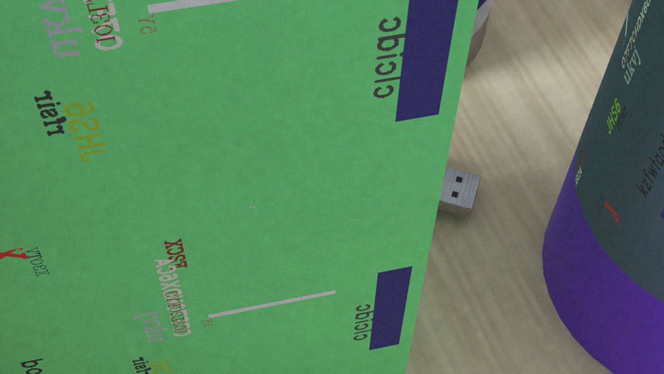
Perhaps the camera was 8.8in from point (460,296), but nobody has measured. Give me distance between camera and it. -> 10.1in
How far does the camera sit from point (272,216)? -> 6.3in
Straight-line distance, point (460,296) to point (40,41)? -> 6.5in
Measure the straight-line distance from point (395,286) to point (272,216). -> 1.6in
